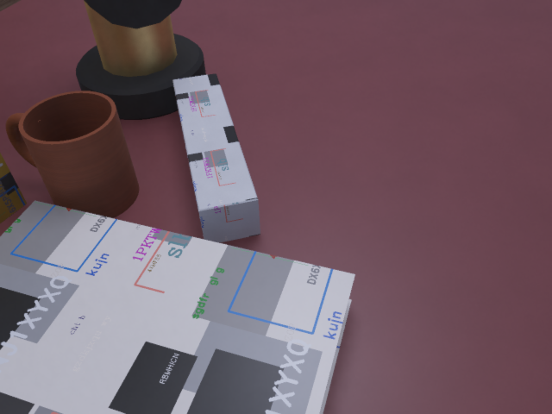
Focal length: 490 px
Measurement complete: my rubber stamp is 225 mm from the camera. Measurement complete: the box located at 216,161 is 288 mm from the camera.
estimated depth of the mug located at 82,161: 264 mm
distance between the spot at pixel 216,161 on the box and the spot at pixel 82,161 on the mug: 73 mm
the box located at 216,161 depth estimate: 288 mm
